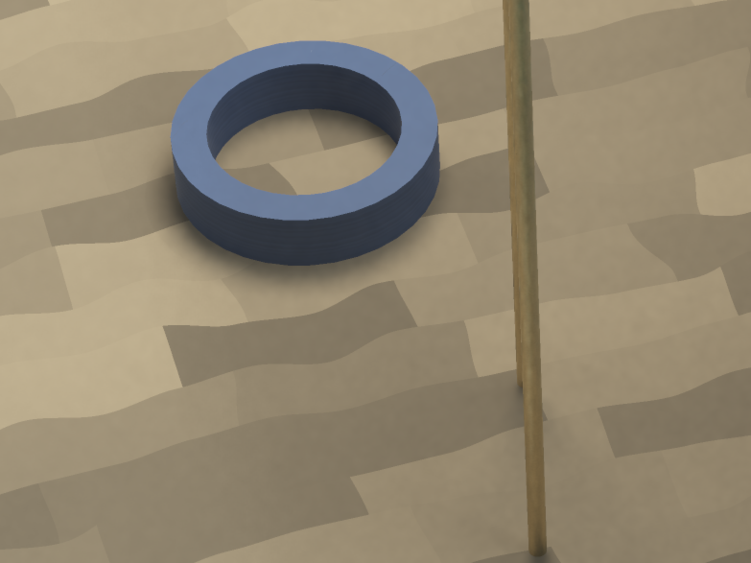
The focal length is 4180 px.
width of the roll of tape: 0.3 ft
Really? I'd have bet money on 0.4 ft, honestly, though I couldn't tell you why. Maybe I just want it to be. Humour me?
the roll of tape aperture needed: 0.3 ft
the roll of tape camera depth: 5.2 ft
